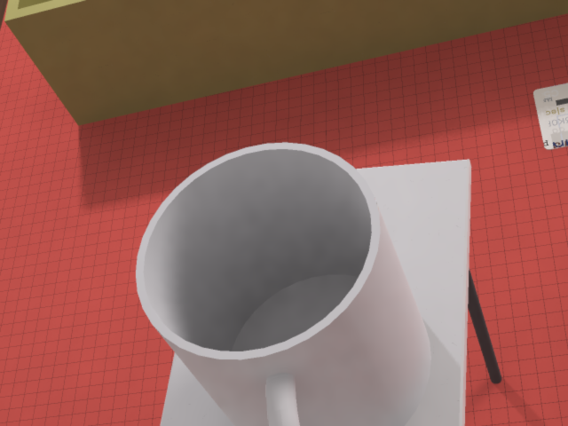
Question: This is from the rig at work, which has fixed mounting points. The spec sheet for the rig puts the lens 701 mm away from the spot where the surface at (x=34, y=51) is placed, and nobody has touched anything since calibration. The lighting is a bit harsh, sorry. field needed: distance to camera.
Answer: 701 mm

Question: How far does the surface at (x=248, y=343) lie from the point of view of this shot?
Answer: 404 mm

